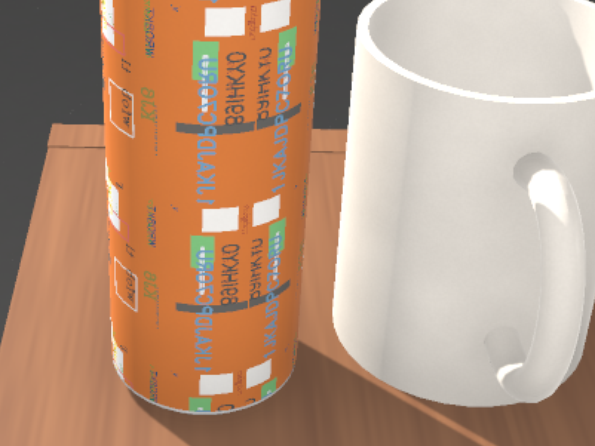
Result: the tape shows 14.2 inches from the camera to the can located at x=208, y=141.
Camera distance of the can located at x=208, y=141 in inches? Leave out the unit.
14.2
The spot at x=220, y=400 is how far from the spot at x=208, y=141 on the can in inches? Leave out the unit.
4
